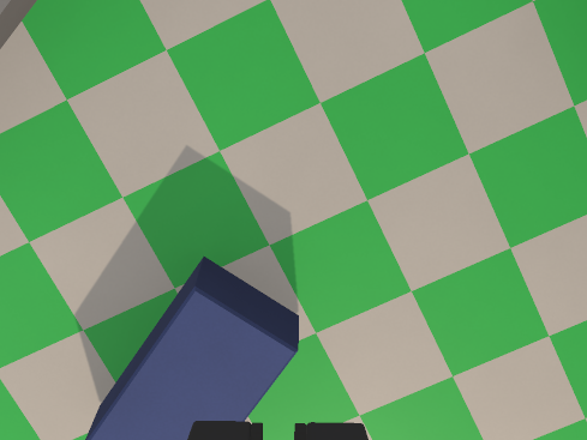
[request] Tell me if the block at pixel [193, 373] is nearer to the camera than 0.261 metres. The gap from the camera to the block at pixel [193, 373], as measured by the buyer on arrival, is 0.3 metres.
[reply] no
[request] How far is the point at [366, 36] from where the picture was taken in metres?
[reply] approx. 0.293 metres
